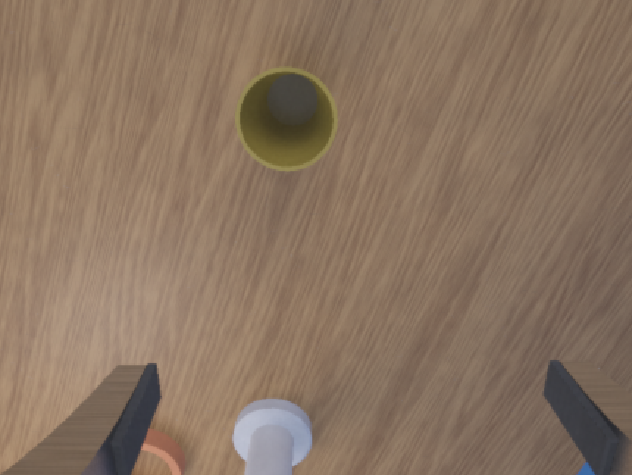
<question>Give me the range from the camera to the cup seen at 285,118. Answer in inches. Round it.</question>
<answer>19 in</answer>
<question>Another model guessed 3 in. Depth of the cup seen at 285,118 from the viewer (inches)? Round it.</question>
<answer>19 in</answer>
